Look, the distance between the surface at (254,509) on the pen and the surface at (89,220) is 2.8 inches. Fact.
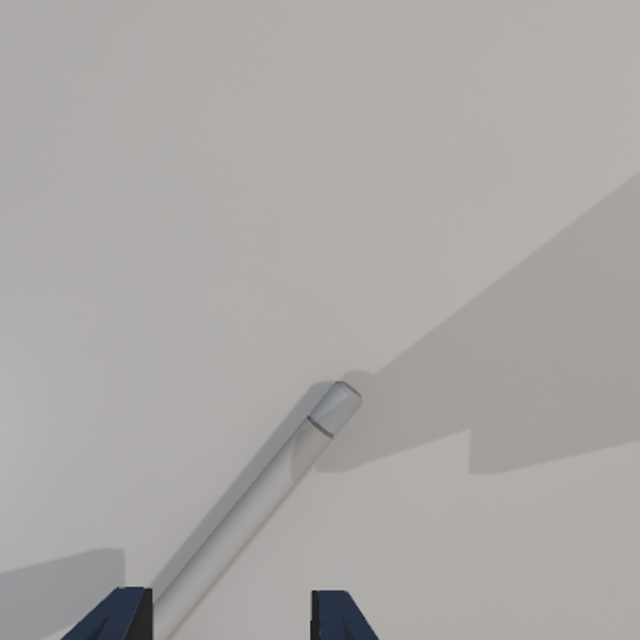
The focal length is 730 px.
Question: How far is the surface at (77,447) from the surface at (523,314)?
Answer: 4 inches

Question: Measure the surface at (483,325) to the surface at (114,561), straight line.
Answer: 3.9 inches

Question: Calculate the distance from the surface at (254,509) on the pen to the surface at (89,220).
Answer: 2.8 inches

